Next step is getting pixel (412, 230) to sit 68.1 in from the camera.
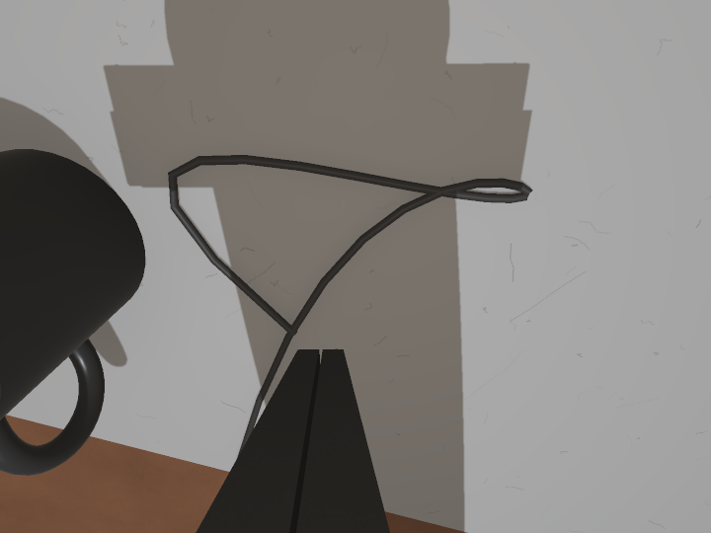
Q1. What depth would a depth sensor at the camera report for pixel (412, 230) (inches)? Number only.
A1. 6.7

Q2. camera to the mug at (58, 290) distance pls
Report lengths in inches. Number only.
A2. 5

